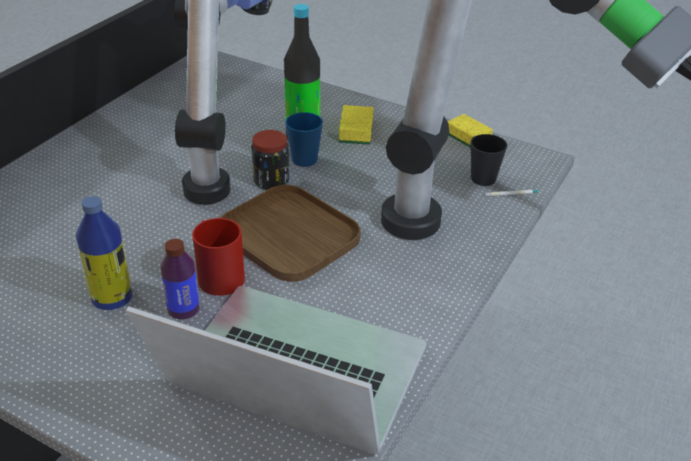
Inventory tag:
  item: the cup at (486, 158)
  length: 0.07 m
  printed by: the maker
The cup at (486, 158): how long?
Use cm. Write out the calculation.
Real span ≈ 7.0 cm (from the question)
So the length is 7.0 cm.
